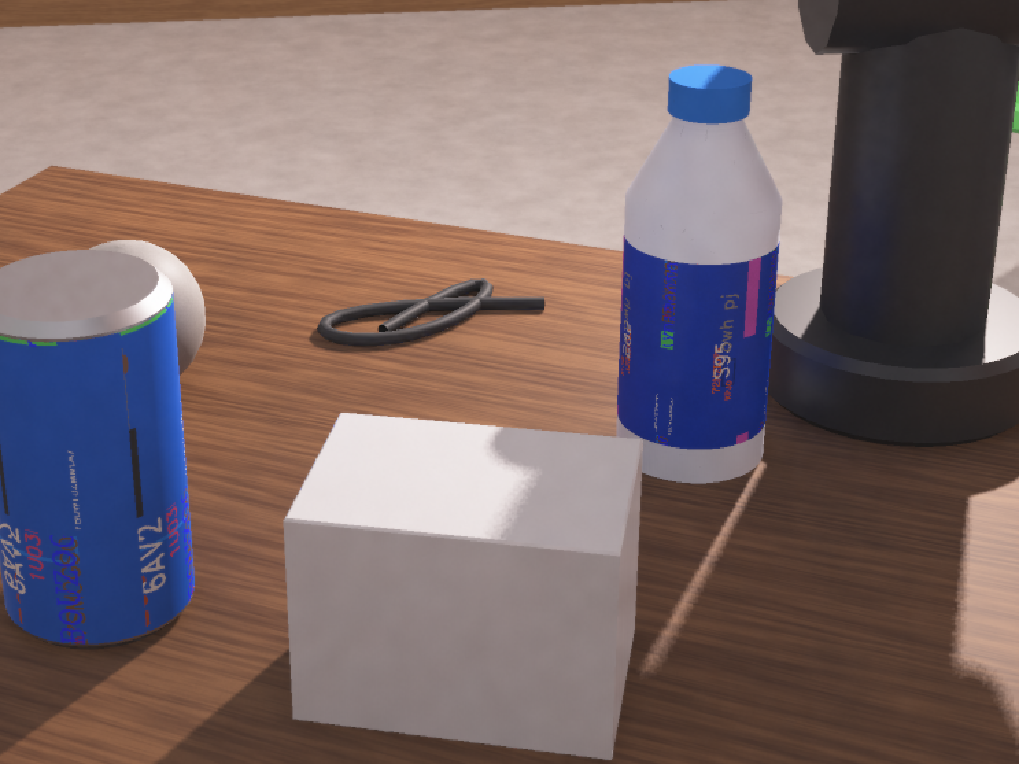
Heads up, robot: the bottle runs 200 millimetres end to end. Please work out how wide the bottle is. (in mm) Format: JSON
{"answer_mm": 71}

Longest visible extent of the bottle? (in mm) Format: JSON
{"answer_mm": 200}

